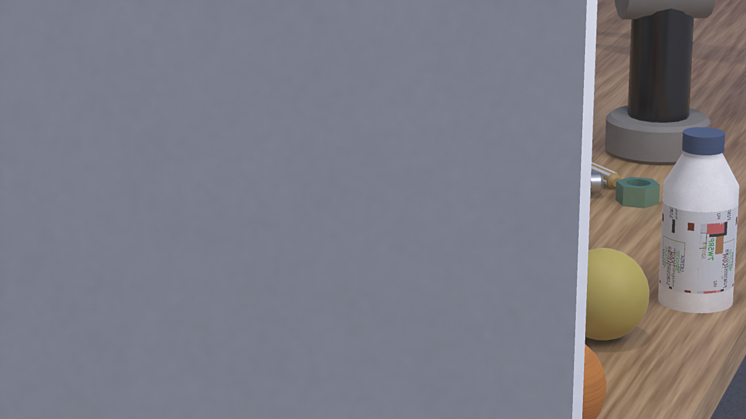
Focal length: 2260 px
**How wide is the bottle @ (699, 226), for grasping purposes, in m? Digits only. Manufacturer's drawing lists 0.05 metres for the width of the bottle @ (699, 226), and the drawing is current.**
0.05

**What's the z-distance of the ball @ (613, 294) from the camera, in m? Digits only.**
1.44

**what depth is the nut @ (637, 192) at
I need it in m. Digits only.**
1.76

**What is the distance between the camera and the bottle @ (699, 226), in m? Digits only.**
1.51

